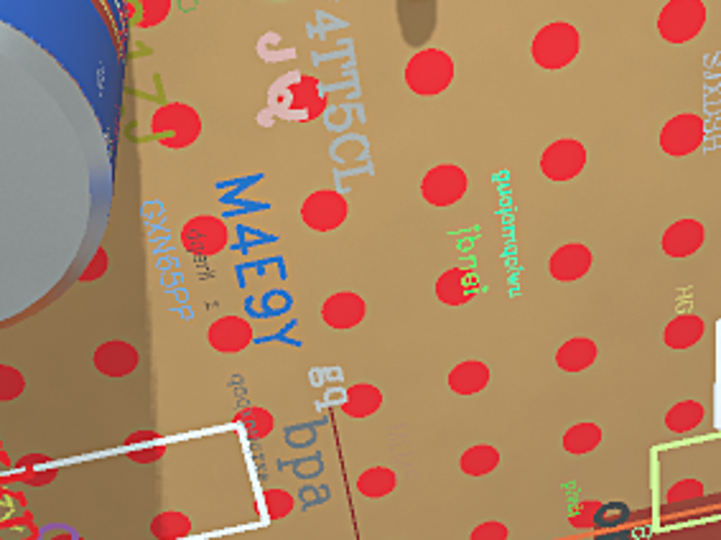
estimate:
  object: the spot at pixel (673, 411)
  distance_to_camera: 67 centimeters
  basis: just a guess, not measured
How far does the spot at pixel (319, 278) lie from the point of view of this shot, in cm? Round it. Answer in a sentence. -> That's 35 centimeters.
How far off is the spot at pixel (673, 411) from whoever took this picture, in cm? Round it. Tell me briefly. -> Maybe 41 centimeters.
